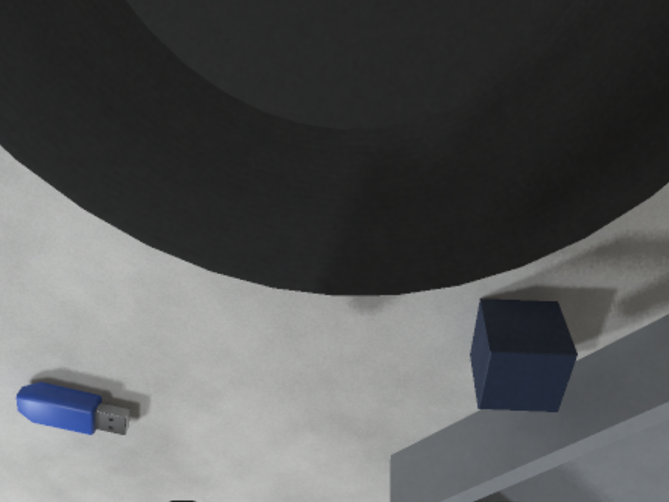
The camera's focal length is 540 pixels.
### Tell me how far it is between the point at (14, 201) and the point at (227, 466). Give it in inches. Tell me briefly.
As the crow flies, the point at (14, 201) to the point at (227, 466) is 5.5 inches.

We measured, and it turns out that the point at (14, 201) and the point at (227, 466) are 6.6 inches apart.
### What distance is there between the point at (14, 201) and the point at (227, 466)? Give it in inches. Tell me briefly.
Measured point to point, the point at (14, 201) and the point at (227, 466) are 6.6 inches apart.

